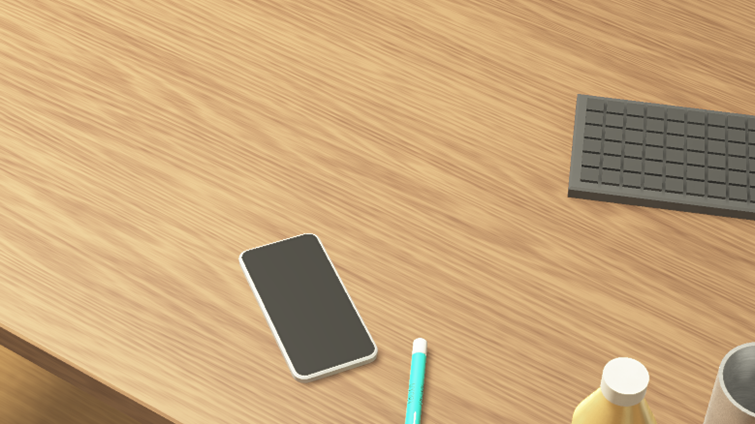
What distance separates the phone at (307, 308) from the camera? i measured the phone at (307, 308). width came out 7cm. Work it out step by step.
True size ≈ 7.0 cm (your figure)
Opposite edges: (269, 324), (345, 288)
Apparent size = √((345 − 269)² + (324 − 288)²) = 84 px
Focal length ≈ 1520 px
Distance from the camera = focal length × true size / apparent size = 1520 × 7.0 / 84 = 126.7 cm
